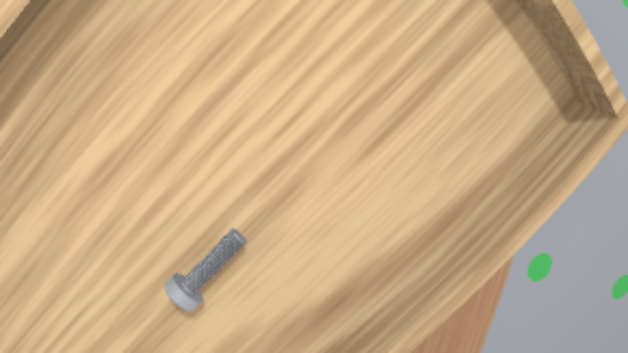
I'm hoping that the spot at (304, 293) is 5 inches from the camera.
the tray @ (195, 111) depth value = 5 inches.
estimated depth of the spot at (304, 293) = 6 inches.
